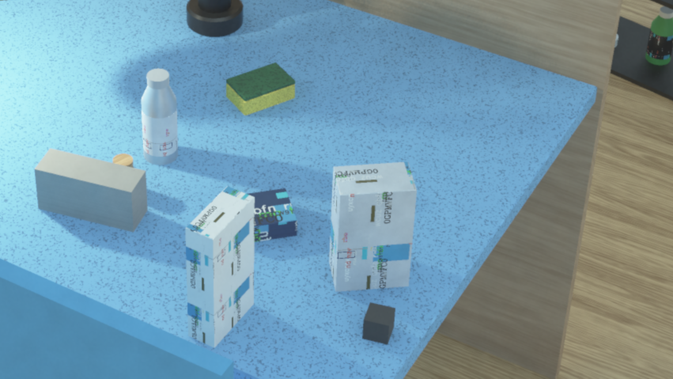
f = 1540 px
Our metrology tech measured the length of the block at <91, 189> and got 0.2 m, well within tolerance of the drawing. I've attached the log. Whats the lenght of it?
0.2 m
